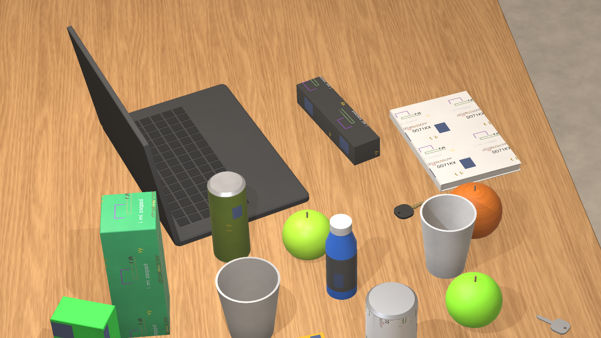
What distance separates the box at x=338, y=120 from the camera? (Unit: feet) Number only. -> 7
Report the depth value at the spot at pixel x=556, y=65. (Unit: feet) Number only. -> 12.4
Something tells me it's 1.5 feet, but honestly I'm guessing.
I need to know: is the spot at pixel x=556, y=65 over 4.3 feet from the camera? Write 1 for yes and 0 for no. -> 1
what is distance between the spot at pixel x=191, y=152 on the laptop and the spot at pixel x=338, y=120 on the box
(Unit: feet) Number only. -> 0.8
